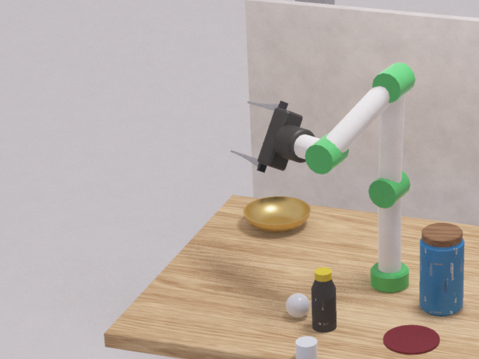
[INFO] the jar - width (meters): 0.08
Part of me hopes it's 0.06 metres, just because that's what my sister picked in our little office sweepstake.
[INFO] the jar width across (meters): 0.08
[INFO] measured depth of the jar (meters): 2.89
